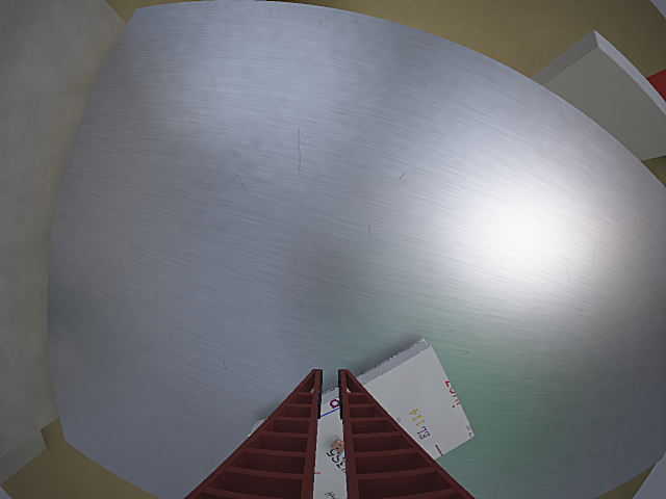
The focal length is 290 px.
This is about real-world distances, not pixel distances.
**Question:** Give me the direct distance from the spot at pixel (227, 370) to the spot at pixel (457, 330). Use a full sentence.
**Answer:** The vector from the spot at pixel (227, 370) to the spot at pixel (457, 330) has a length of 0.234 metres.

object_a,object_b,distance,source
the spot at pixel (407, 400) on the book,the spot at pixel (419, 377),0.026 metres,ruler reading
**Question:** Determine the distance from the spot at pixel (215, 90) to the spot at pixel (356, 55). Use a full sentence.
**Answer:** From the spot at pixel (215, 90) to the spot at pixel (356, 55) it is 0.148 metres.

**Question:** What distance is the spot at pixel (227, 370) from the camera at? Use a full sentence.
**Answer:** In camera coordinates, the spot at pixel (227, 370) has a depth of 0.255 metres.

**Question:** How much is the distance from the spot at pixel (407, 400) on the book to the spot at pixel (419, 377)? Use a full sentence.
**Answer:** Taking depth into account, the spot at pixel (407, 400) on the book and the spot at pixel (419, 377) are 0.026 metres apart.

